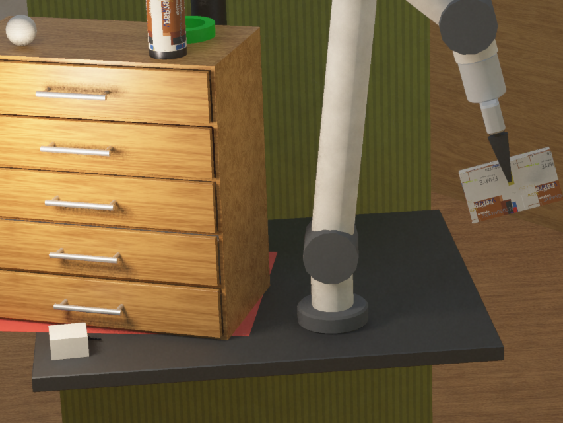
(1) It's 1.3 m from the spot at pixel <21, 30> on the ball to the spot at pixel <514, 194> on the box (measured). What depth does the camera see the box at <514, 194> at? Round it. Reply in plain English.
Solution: That's 4.6 m.
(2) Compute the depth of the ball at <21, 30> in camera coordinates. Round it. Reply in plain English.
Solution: The depth is 4.7 m.
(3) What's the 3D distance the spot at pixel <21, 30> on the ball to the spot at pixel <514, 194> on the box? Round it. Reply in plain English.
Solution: It comes to 1.3 m.
